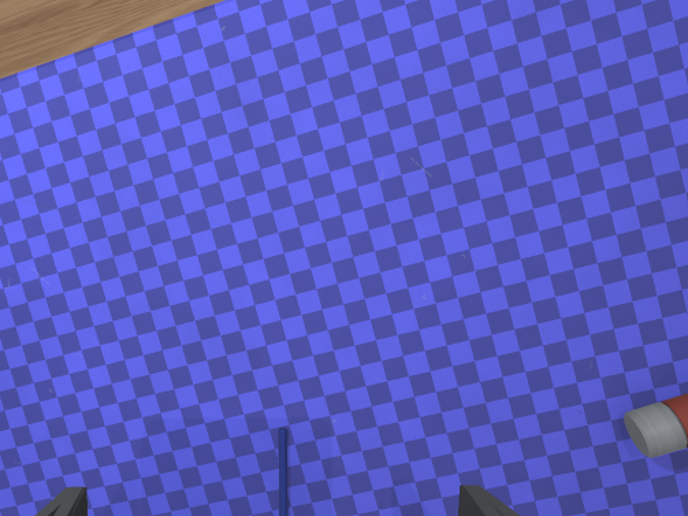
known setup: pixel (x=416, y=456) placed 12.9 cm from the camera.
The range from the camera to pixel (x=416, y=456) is 12.9 cm.
